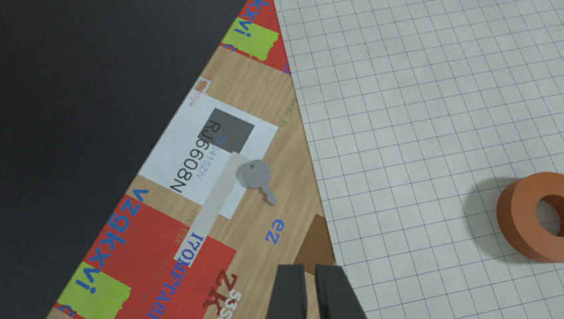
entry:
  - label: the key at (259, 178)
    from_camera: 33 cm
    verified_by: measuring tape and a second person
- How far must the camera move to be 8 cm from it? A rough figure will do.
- That comes to 25 cm.
